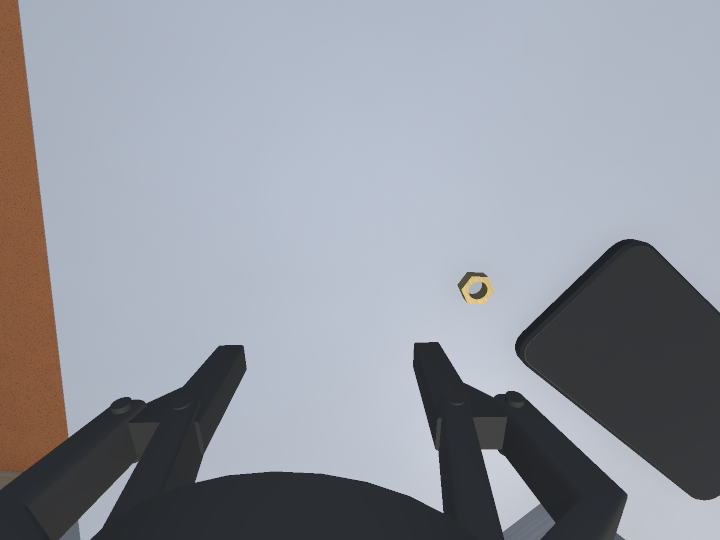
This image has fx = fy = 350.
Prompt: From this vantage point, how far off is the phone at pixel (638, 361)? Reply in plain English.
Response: The camera sees the phone at pixel (638, 361) at a depth of 0.163 metres.

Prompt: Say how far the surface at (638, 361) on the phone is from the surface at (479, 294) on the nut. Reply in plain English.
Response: The 3D distance between the surface at (638, 361) on the phone and the surface at (479, 294) on the nut comes to 0.083 metres.

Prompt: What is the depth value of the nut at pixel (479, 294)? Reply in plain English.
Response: The nut at pixel (479, 294) is at a depth of 0.157 metres.

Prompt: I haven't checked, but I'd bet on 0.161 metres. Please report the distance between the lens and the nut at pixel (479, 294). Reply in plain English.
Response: Relative to the camera, the nut at pixel (479, 294) sits at a depth of 0.157 metres.

